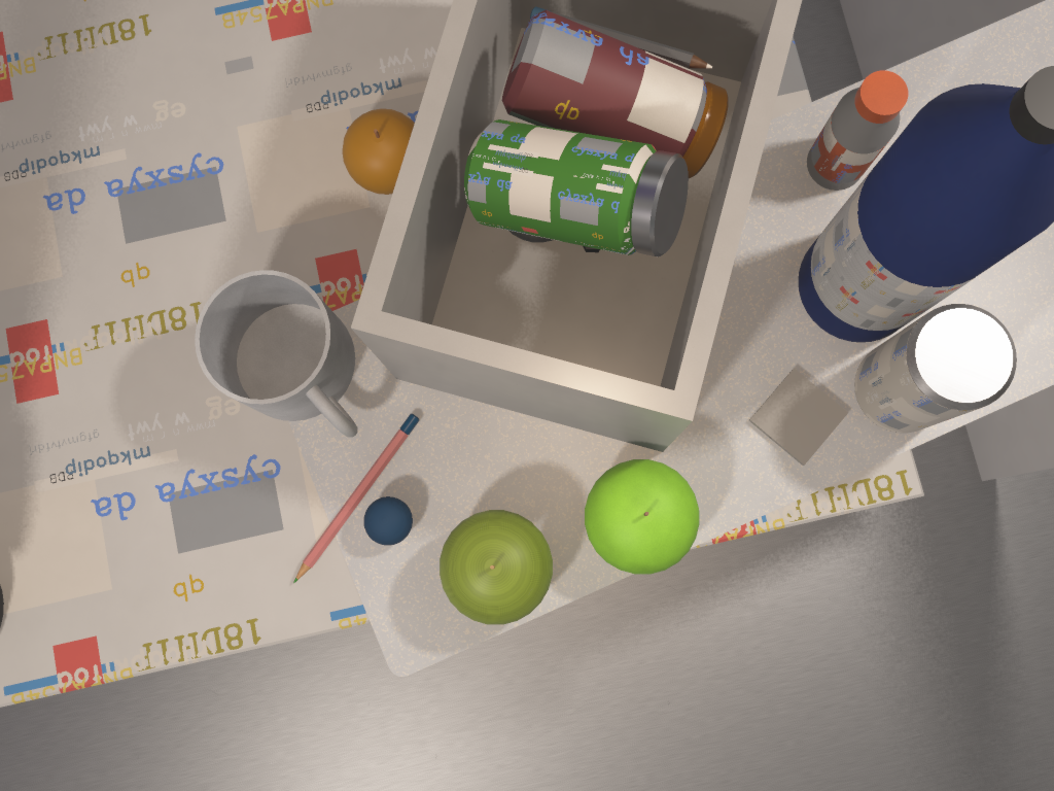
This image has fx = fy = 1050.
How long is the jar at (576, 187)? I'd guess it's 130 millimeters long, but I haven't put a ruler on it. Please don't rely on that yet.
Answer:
131 millimeters
